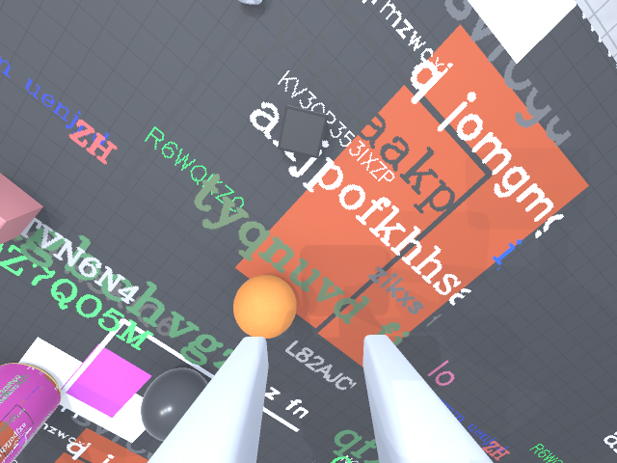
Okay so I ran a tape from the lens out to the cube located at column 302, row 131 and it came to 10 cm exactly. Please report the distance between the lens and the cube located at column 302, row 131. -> 10 cm
